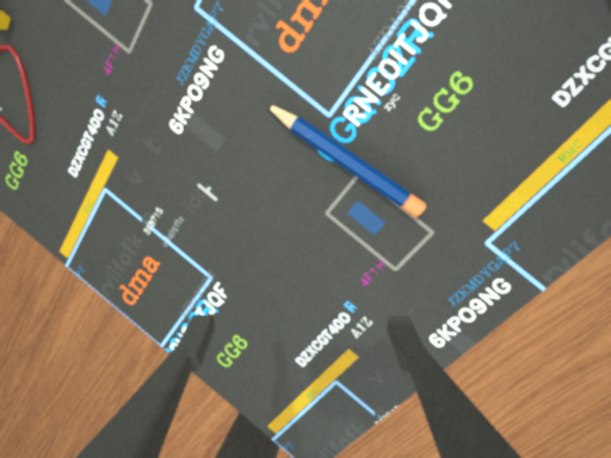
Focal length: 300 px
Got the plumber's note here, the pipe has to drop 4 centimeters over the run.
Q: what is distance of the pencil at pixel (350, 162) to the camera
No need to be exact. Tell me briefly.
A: Roughly 19 centimeters from the viewpoint.
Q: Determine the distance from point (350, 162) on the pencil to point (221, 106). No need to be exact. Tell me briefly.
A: ~10 centimeters
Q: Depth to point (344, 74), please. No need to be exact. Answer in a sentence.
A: The depth is 18 centimeters.
